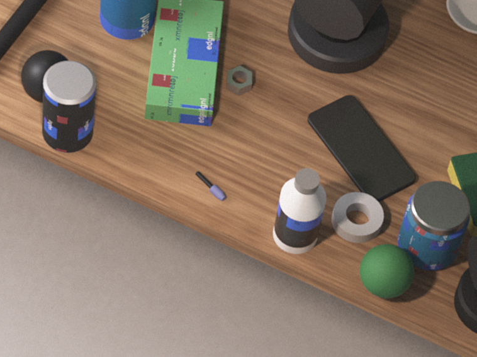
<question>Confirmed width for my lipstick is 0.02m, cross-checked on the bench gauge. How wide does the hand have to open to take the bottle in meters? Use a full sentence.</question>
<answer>Edge to edge, the bottle spans 0.05m.</answer>
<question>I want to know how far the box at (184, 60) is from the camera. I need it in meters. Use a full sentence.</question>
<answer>The camera sees the box at (184, 60) at a depth of 2.78m.</answer>
